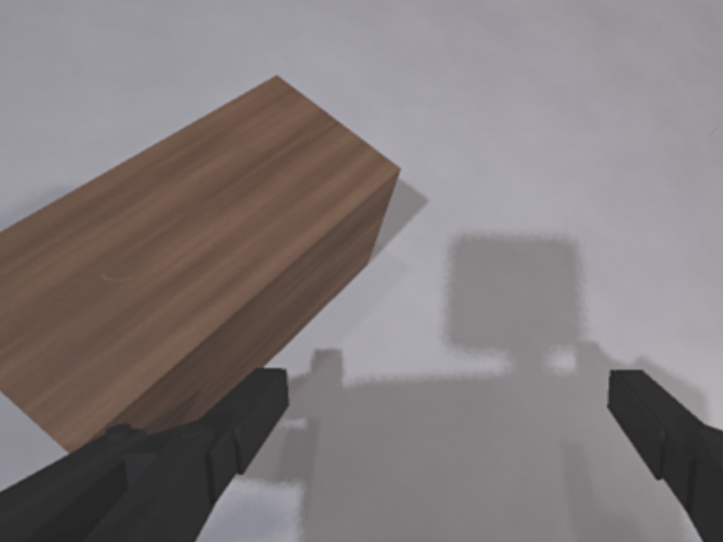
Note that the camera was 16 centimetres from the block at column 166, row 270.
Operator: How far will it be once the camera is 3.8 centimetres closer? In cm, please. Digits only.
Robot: 12.2
